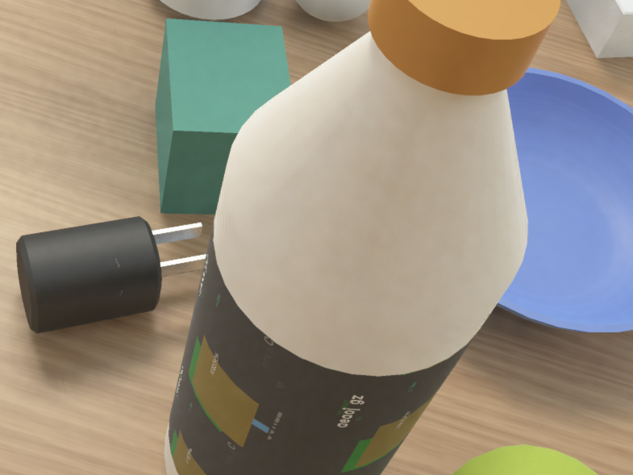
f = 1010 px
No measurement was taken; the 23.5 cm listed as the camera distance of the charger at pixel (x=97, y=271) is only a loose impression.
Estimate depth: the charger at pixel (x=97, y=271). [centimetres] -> about 31.5 cm
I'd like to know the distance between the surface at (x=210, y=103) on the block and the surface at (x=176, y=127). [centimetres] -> about 1.6 cm
